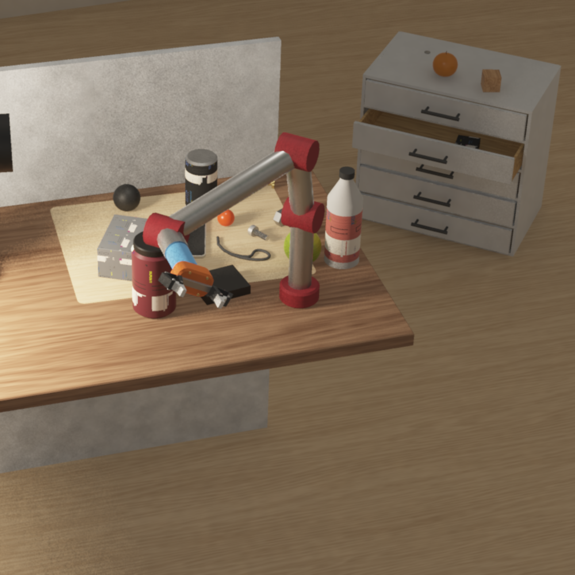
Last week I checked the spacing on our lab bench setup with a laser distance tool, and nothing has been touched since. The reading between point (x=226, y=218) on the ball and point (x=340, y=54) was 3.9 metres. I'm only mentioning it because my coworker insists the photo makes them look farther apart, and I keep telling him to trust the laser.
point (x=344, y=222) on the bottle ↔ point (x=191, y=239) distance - 0.45 metres
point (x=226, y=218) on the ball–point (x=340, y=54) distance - 3.9 metres
